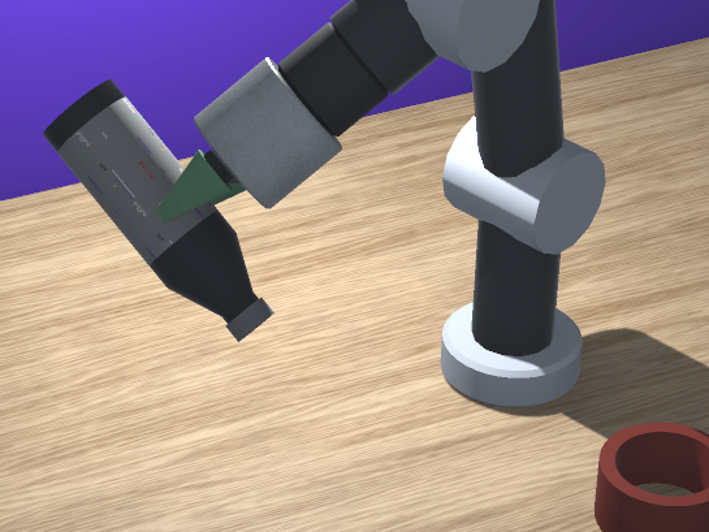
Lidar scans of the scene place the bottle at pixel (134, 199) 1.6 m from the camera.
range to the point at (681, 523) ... 1.8 m
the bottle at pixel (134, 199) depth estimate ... 1.6 m
